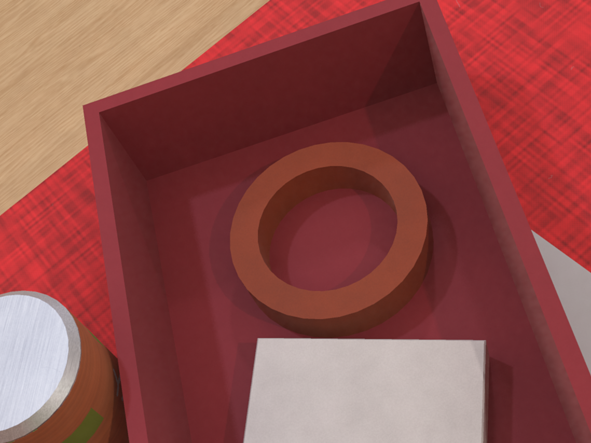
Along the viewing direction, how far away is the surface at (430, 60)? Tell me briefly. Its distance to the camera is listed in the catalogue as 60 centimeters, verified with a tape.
That's 60 centimeters.
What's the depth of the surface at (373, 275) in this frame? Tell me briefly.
The camera is 53.8 centimeters from the surface at (373, 275).
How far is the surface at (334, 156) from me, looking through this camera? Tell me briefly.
That's 58.1 centimeters.
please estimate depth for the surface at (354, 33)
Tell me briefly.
The camera is 56.7 centimeters from the surface at (354, 33).
